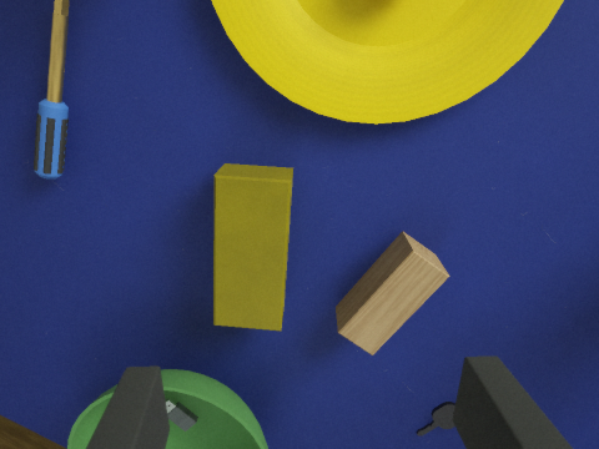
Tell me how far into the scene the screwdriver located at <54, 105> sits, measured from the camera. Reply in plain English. The camera is separated from the screwdriver located at <54, 105> by 28 cm.
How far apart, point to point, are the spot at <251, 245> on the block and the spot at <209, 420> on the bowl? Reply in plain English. The 3D distance between the spot at <251, 245> on the block and the spot at <209, 420> on the bowl comes to 19.5 cm.
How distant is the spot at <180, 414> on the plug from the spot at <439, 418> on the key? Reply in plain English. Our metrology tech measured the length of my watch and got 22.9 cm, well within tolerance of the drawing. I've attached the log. Taking depth into account, the spot at <439, 418> on the key and the spot at <180, 414> on the plug are 22.2 cm apart.
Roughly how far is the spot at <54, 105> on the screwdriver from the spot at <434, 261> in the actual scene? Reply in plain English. Measured in 3D, the distance from the spot at <54, 105> on the screwdriver to the spot at <434, 261> is 27.8 cm.
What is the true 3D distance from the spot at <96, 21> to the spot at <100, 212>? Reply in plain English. As the crow flies, the spot at <96, 21> to the spot at <100, 212> is 13.4 cm.
